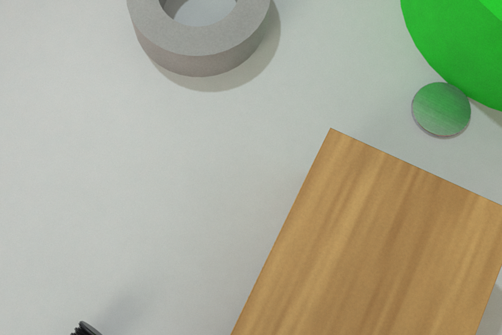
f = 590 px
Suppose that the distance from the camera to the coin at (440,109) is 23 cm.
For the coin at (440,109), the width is 2.2 cm.
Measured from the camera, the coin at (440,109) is 23 cm away.
